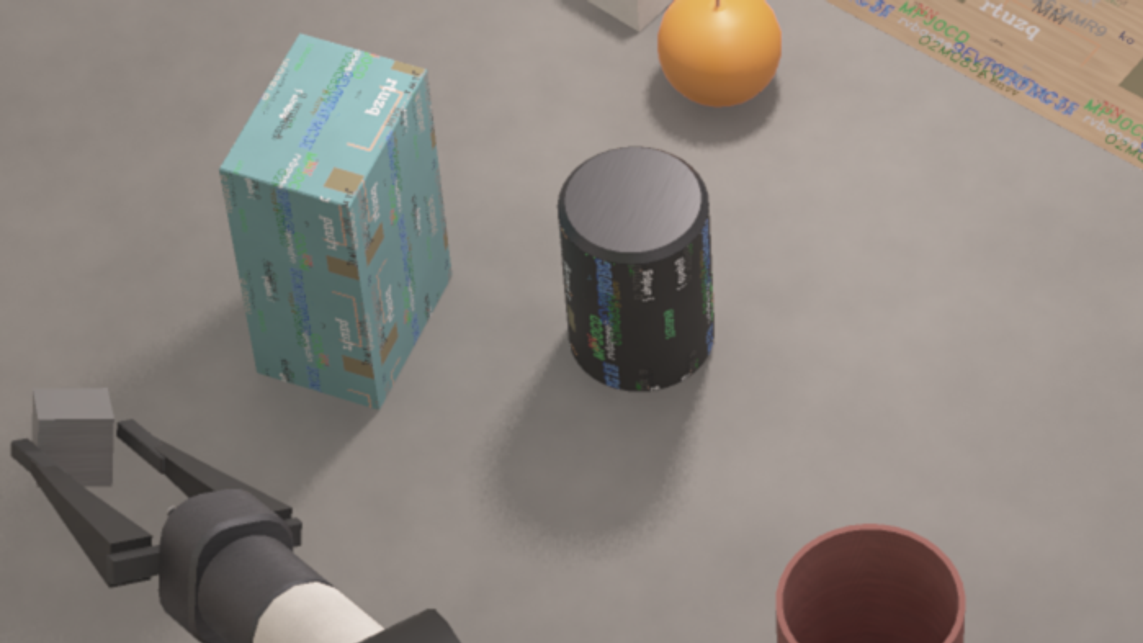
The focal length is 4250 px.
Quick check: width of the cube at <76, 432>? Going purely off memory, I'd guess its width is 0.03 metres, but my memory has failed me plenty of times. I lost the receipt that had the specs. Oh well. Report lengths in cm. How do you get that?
Depth ~ 182.7 cm
Edge pixels: (31, 437), (113, 437)
Apparent size = 113 - 31 = 82 px
Real size = depth * apparent size / focal length = 182.7 * 82 / 4250 = 3.5 cm
